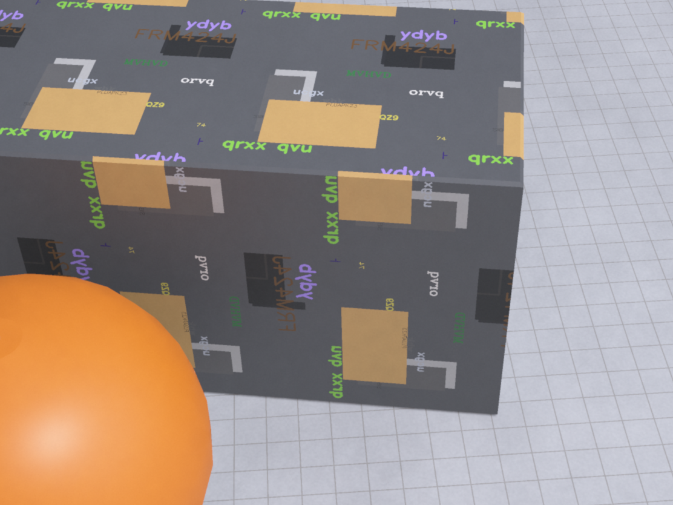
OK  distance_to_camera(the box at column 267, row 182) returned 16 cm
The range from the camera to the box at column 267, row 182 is 16 cm.
